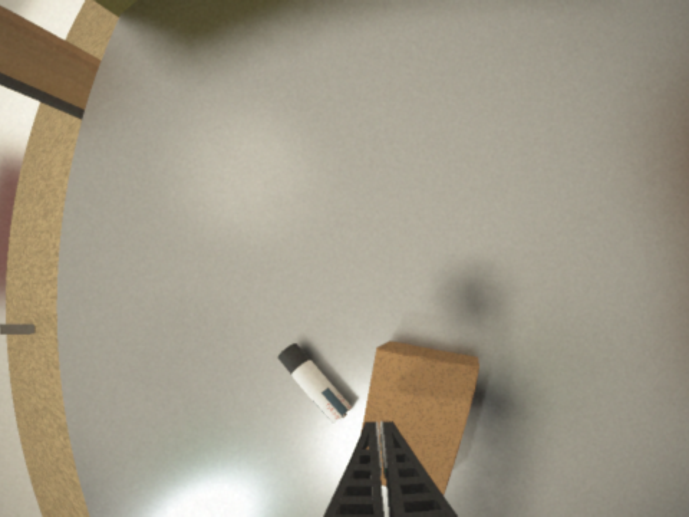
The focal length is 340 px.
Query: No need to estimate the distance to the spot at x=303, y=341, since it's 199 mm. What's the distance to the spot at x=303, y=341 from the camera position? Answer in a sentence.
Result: In camera coordinates, the spot at x=303, y=341 has a depth of 199 mm.
